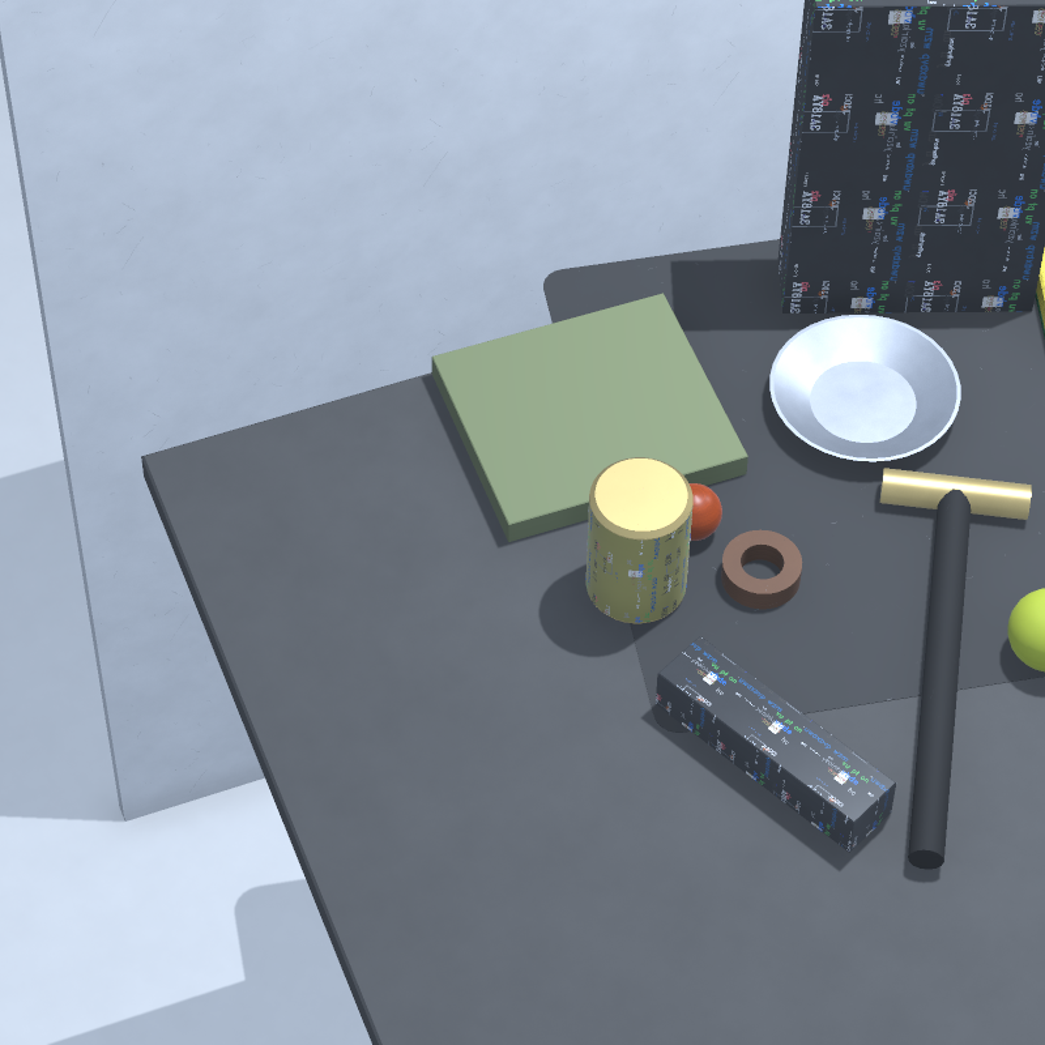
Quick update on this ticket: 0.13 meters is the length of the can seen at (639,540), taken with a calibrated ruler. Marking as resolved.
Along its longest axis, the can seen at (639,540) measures 0.13 meters.
